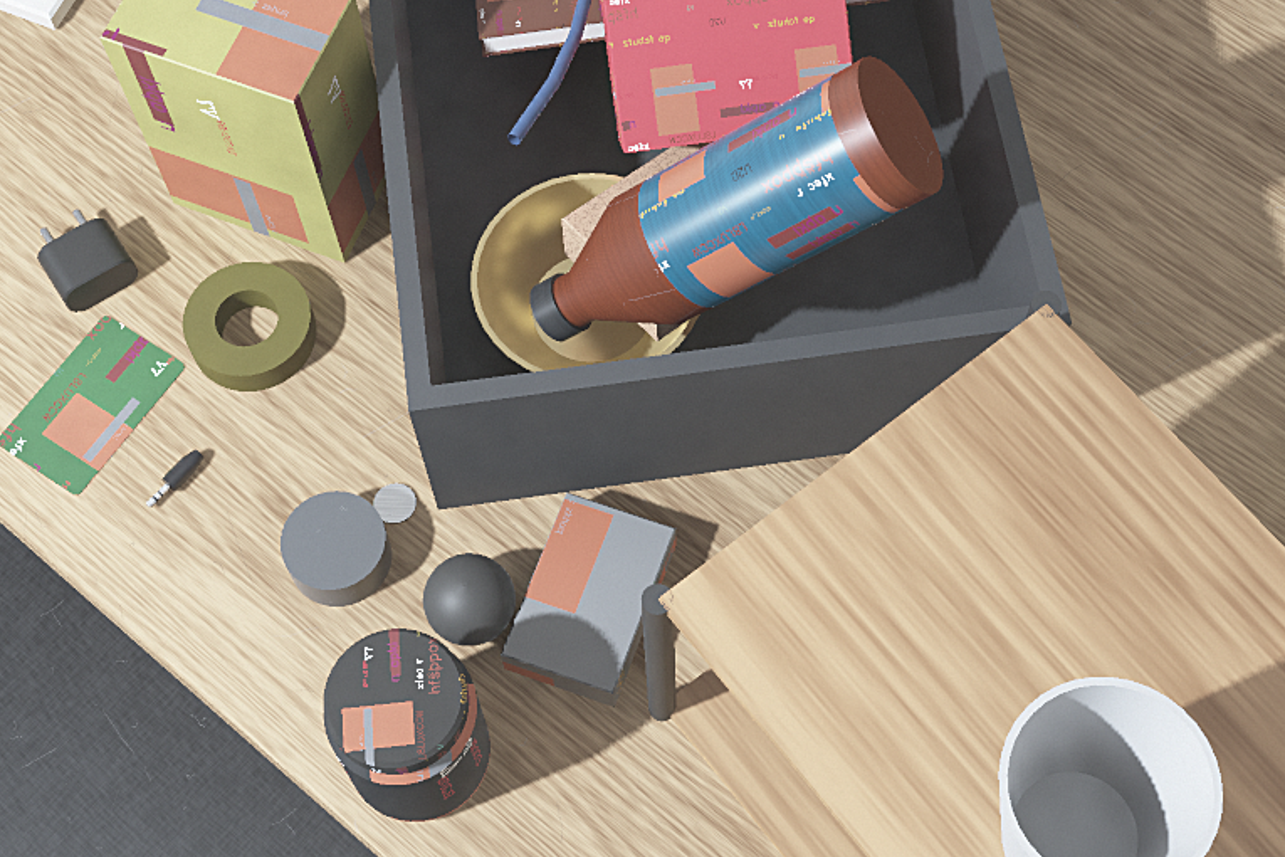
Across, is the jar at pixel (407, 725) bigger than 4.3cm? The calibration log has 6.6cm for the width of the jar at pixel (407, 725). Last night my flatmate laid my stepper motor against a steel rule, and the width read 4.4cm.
Yes.

